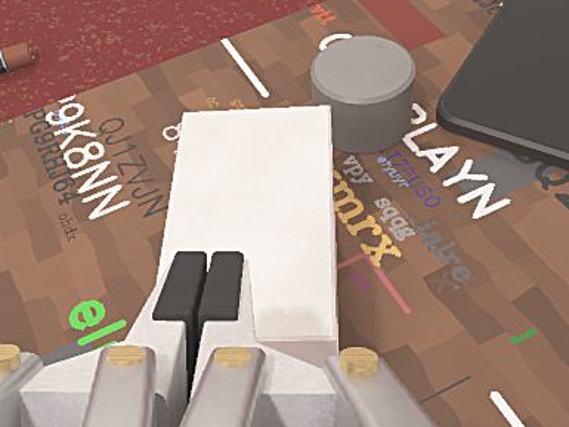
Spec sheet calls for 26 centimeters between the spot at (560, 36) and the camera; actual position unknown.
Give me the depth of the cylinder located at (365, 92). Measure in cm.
25.9 centimeters
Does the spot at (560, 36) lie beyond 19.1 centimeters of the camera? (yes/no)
yes
